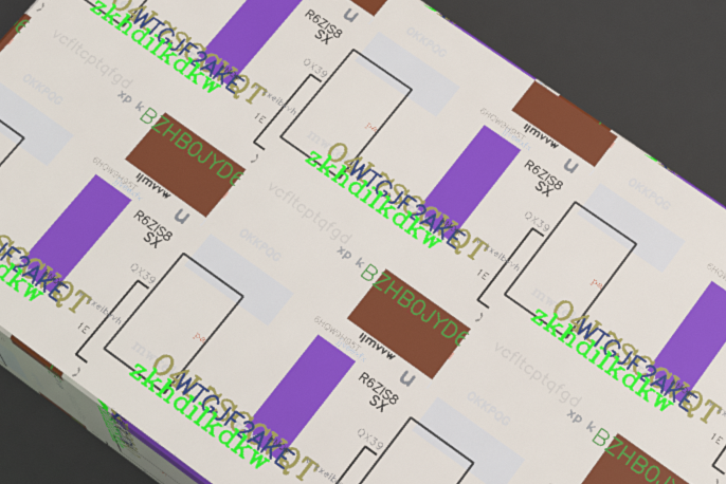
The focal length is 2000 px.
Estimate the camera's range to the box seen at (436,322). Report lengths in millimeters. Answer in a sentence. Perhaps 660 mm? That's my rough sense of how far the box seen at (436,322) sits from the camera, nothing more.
In camera coordinates, the box seen at (436,322) has a depth of 406 mm.
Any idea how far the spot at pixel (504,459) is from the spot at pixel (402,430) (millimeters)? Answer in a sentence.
The straight-line distance between the spot at pixel (504,459) and the spot at pixel (402,430) is 21 mm.
